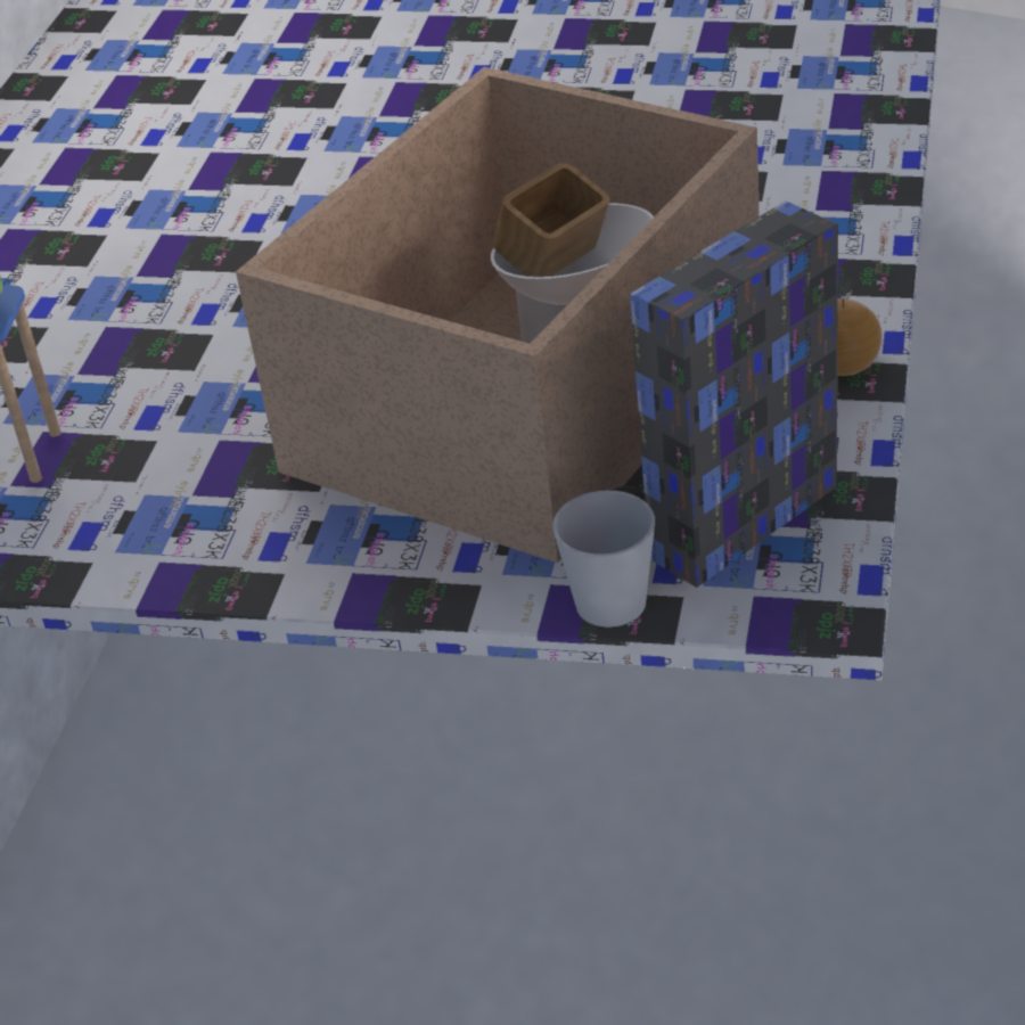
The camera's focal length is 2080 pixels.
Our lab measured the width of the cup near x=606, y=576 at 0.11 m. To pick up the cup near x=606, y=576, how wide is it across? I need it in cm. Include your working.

Real size ≈ 11.0 cm (given)
There's nothing to calculate: the width is 11.0 cm.
